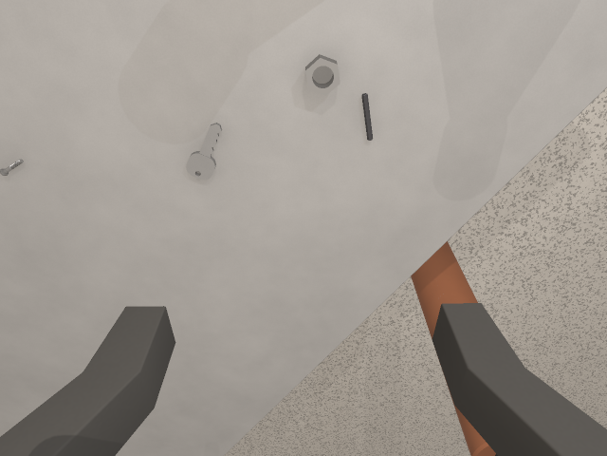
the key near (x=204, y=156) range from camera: 0.273 m
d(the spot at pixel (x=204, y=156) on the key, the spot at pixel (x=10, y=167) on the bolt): 0.136 m
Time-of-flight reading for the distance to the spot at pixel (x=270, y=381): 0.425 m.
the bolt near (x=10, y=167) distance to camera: 0.278 m
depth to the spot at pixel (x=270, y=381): 0.425 m
